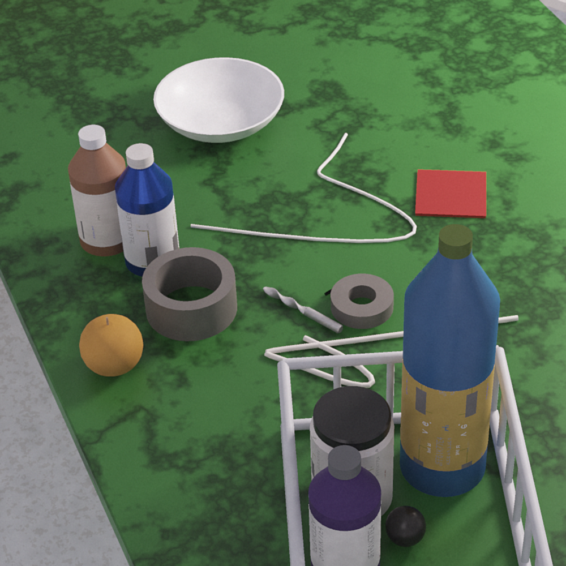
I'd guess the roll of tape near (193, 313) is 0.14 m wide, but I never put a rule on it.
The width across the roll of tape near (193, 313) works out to 0.1 m.
